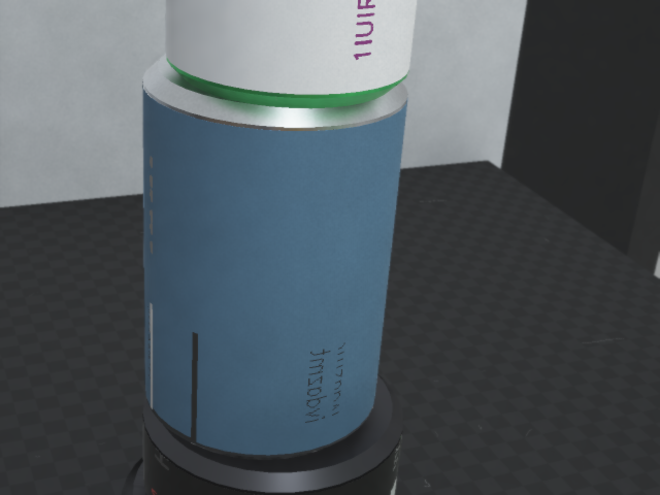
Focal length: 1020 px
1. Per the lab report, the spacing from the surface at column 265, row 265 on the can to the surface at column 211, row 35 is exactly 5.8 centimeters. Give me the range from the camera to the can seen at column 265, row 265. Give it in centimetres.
25.5 centimeters.
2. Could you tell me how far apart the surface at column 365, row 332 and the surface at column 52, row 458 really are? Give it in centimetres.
It comes to 16.3 centimeters.
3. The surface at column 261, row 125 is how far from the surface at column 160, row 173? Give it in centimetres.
It comes to 3.5 centimeters.
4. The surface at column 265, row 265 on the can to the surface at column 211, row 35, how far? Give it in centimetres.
Using the given value, 5.8 centimeters.
